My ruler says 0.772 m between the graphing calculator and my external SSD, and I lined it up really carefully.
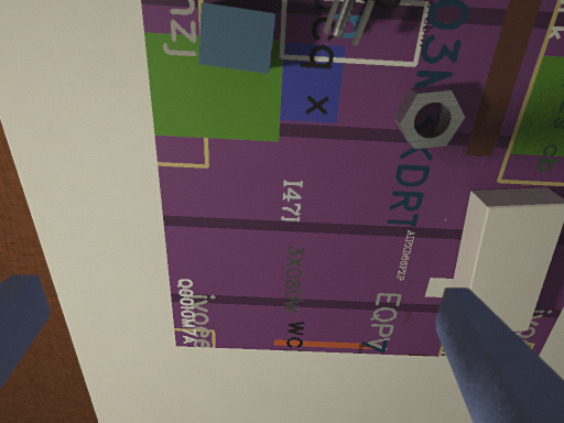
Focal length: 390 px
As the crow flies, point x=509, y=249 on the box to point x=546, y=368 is 0.148 m.
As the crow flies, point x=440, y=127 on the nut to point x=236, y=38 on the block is 0.103 m.
